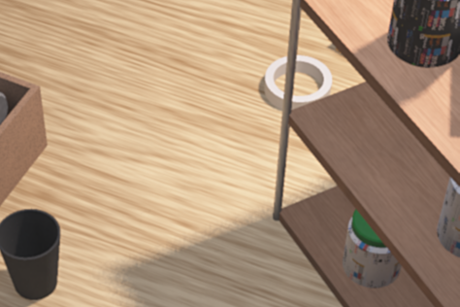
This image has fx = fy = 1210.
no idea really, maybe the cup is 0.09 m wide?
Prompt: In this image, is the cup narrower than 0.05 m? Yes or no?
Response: No.

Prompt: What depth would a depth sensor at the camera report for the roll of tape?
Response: 1.84 m.

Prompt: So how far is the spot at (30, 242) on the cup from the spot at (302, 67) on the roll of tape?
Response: 0.53 m.

